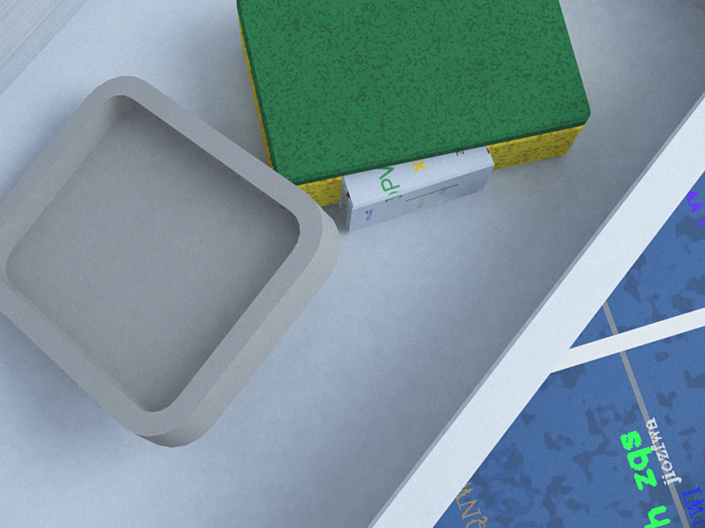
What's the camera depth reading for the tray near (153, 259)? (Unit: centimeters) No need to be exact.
37 cm

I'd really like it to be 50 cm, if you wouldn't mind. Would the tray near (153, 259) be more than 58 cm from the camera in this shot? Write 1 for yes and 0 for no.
0

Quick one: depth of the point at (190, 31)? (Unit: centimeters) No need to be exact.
42 cm

